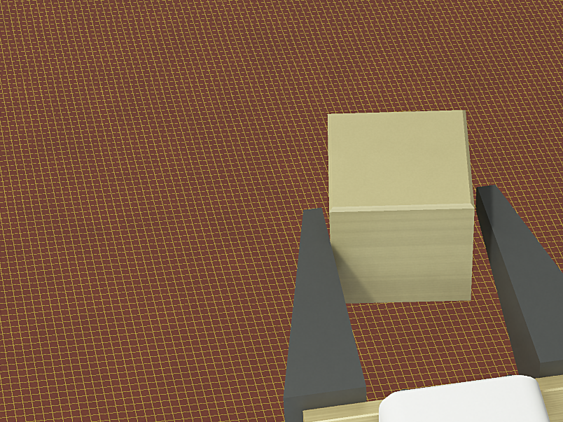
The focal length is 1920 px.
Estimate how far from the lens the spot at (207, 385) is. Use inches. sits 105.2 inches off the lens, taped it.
105.2 inches
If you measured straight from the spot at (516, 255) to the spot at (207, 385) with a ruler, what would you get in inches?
70.3 inches
